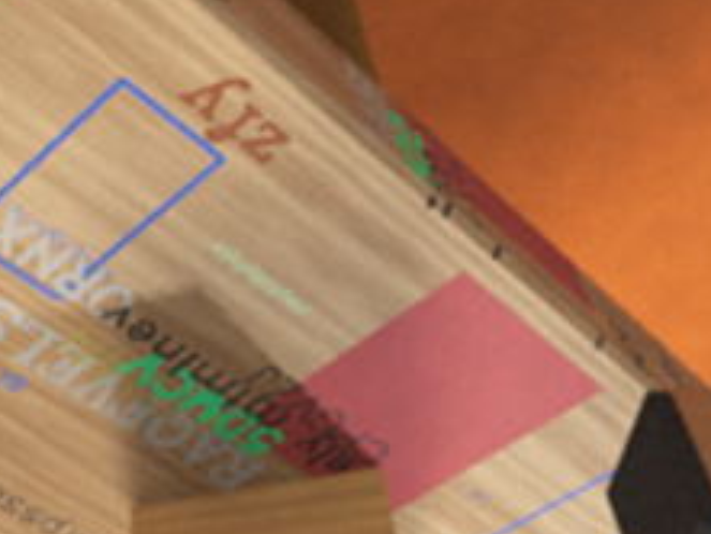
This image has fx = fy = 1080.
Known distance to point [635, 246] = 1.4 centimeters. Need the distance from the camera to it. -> 1.4 centimeters can't be right. It looks like about 150.4 centimeters.
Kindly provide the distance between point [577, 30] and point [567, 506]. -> about 106.9 centimeters
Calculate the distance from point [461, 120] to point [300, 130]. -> about 115.8 centimeters
